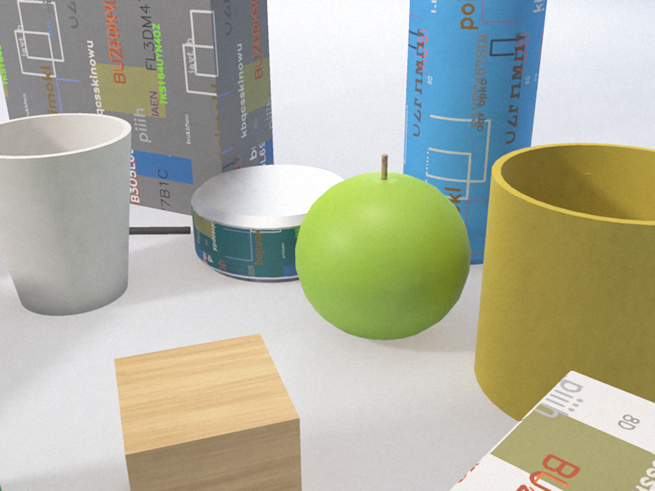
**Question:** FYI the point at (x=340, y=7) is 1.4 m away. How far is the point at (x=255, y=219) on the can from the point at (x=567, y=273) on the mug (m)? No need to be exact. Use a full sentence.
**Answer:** Measured point to point, the point at (x=255, y=219) on the can and the point at (x=567, y=273) on the mug are 0.16 m apart.

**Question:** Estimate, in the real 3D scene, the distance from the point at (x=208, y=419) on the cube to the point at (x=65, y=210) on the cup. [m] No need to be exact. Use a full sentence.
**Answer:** A string stretched from the point at (x=208, y=419) on the cube to the point at (x=65, y=210) on the cup would measure 0.15 m.

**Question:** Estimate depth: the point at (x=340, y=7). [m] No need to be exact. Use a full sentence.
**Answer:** The scene depth at the point at (x=340, y=7) is 1.4 m.

